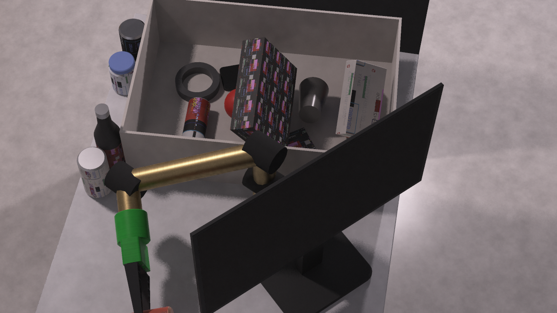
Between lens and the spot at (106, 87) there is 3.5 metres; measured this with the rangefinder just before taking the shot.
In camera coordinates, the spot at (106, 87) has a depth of 3.5 metres.
